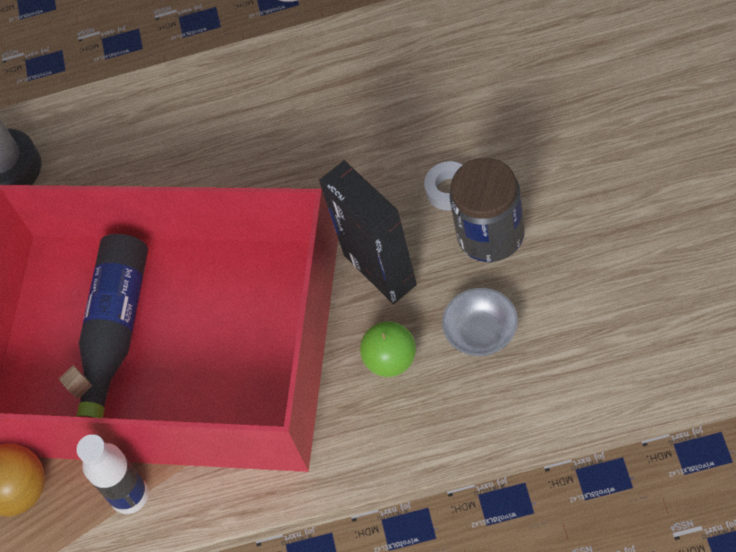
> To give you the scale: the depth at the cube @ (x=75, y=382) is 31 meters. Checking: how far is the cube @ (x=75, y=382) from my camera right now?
About 1.72 meters, going by the photo. Is 31 meters a typo?
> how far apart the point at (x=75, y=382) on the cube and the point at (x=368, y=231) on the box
around 0.39 meters
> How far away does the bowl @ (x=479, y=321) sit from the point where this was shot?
around 1.75 meters
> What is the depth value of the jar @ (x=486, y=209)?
around 1.69 meters
